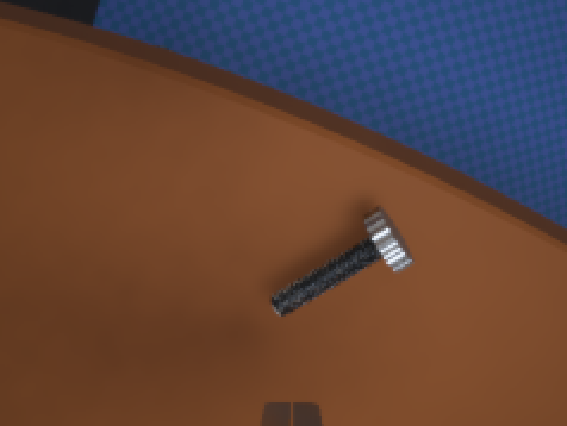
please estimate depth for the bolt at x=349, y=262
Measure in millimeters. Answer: 125
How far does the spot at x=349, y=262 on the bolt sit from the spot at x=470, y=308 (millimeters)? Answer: 56
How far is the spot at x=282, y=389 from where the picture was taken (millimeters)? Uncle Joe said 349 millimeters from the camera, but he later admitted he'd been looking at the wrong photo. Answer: 167
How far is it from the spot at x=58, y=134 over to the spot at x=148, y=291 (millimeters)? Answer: 61
